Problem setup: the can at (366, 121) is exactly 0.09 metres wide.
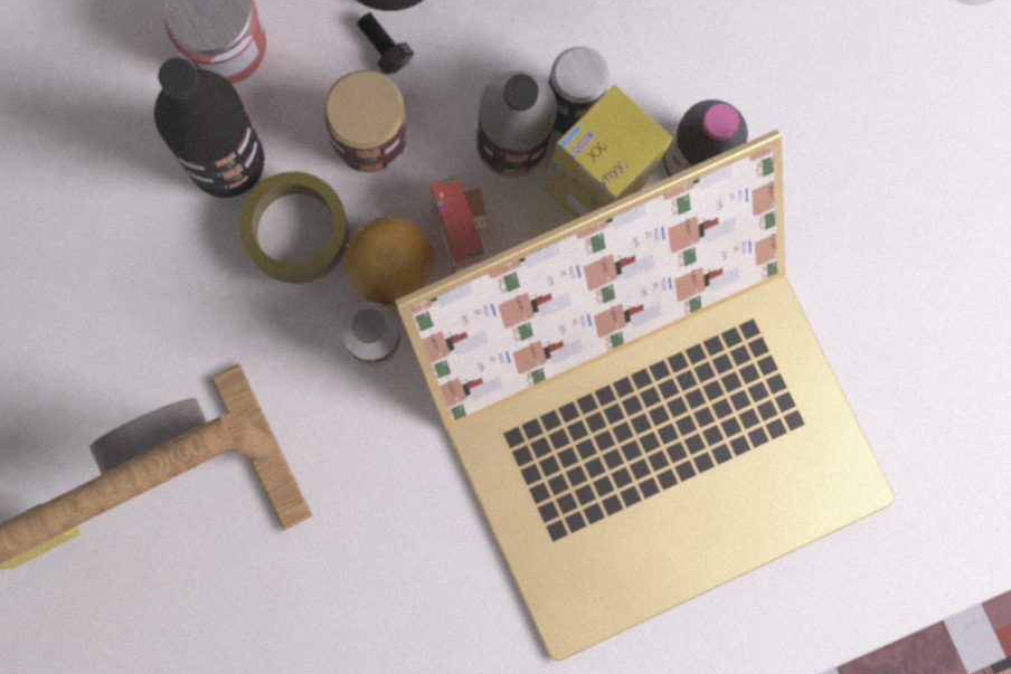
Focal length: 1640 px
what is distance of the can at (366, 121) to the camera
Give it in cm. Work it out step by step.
Actual size = 9.0 cm (your figure)
Opposite edges: (325, 124), (403, 117)
Apparent size = sqrt((403 - 325)^2 + (124 - 117)^2) = 78 px
Depth = focal length * actual size / apparent size = 1640 * 9.0 / 78 = 189.2 cm
